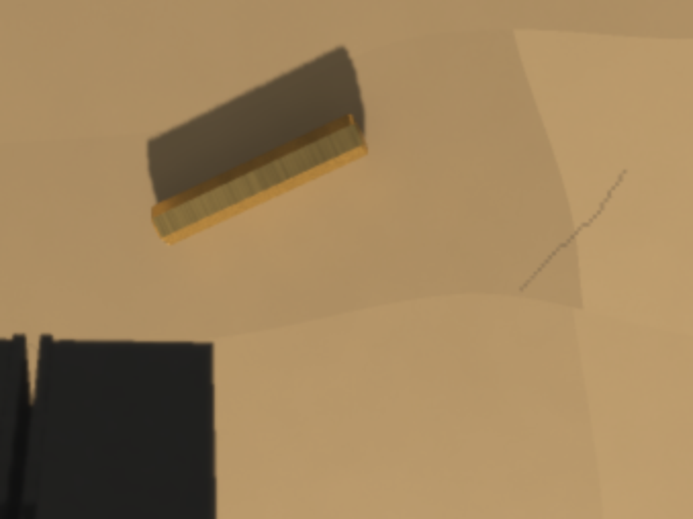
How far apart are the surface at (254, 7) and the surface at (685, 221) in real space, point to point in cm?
8.8 centimetres
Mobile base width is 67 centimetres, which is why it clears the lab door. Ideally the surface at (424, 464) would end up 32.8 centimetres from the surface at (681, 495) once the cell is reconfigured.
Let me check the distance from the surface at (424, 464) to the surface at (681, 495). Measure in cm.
4.7 centimetres
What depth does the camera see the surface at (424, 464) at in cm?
25.8 centimetres
